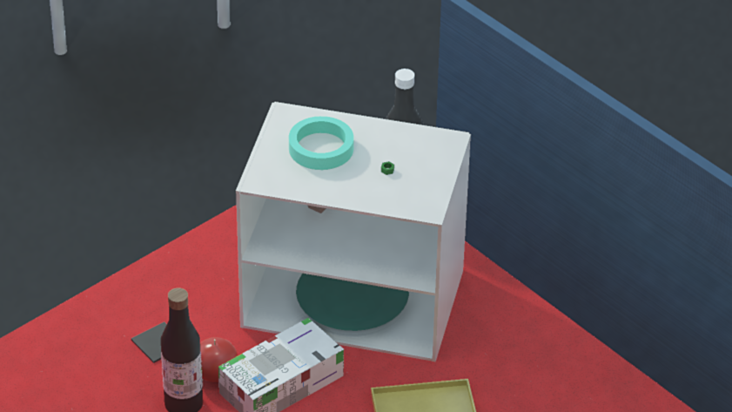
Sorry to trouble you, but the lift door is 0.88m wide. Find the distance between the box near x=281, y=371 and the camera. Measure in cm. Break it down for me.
True size ≈ 10.6 cm
Edge pixels: (264, 341), (298, 400)
Size in the image = √((298 - 264)² + (400 - 341)²) = 68 px
Focal length ≈ 2460 px
Distance = focal length · true size / size in the image = 2460 · 10.6 / 68 = 383.5 cm
